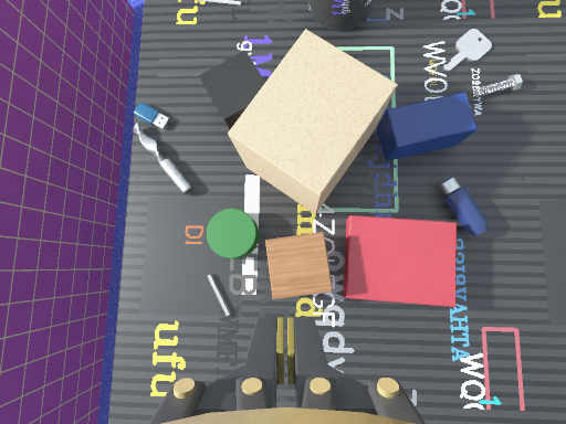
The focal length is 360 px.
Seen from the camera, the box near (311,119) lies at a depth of 250 millimetres.
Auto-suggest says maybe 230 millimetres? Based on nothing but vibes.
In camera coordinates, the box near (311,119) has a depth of 250 millimetres.
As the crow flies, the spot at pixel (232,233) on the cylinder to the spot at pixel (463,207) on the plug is 198 millimetres.
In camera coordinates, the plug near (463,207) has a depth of 305 millimetres.
